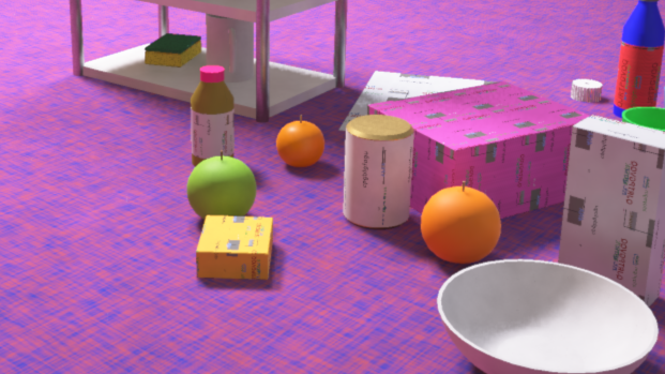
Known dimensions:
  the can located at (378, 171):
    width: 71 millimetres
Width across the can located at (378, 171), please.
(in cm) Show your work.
Real size = 7.1 cm (as stated)
So the width is 7.1 cm.
